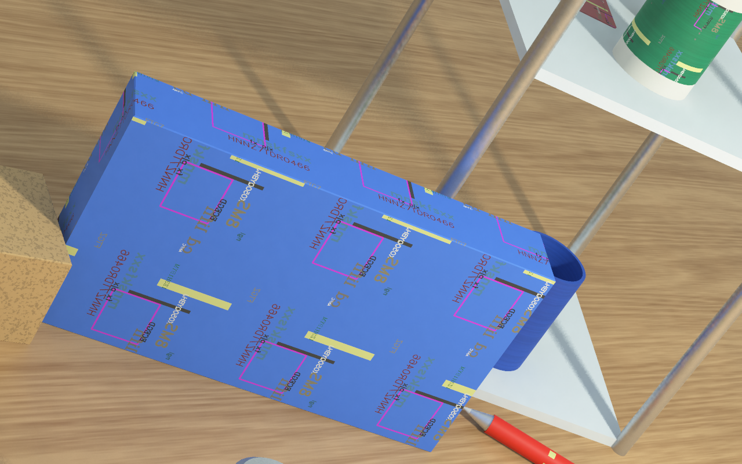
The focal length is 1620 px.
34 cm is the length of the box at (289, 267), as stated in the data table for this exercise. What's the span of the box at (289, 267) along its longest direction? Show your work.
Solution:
Actual size ≈ 34.0 cm (as stated)
So the length is 34.0 cm.
